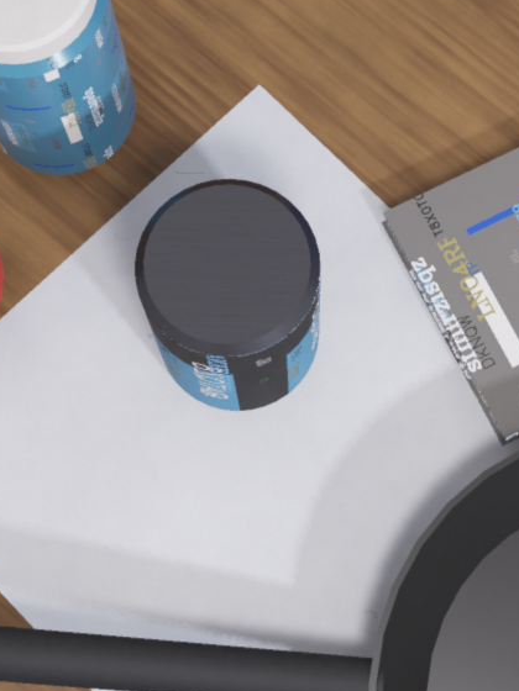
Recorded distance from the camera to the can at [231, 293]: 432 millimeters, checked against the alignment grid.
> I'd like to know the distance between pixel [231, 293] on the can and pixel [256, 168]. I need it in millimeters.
104 millimeters
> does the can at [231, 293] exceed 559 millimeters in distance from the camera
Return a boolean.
False
